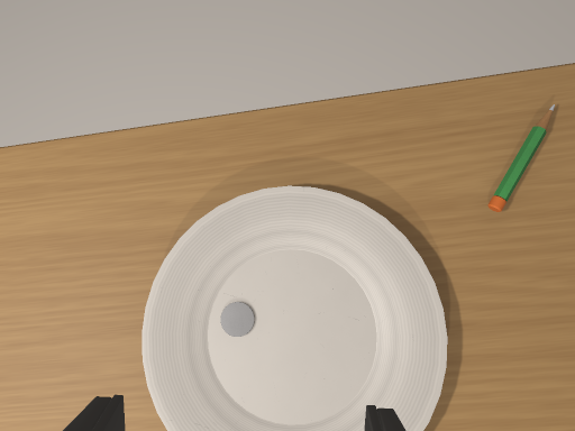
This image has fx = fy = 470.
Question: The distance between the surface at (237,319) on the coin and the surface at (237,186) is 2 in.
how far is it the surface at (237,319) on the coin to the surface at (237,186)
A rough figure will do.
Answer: Straight line: 2 in.

